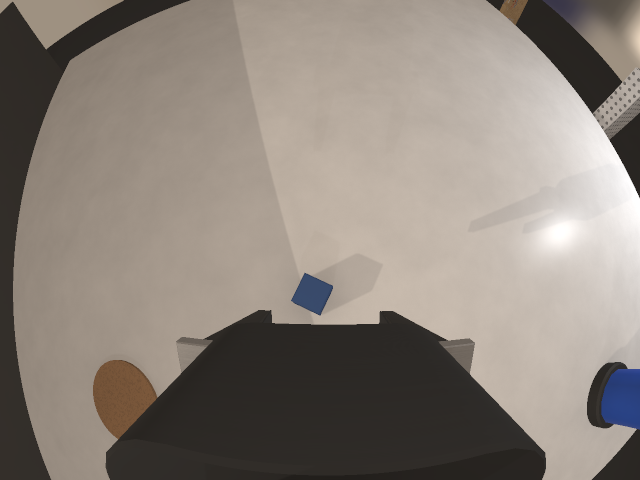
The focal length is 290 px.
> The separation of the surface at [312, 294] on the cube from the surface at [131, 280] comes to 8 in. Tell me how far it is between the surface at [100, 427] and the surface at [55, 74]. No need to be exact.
32 in
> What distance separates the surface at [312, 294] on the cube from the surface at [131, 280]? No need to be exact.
8 in
